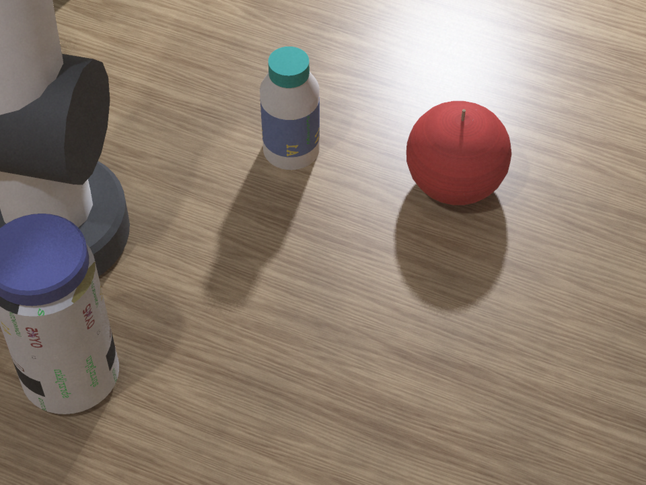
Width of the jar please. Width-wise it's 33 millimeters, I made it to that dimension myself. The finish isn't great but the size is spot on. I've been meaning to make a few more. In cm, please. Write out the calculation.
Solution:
Actual size = 3.3 cm (given)
Answer: 3.3 cm
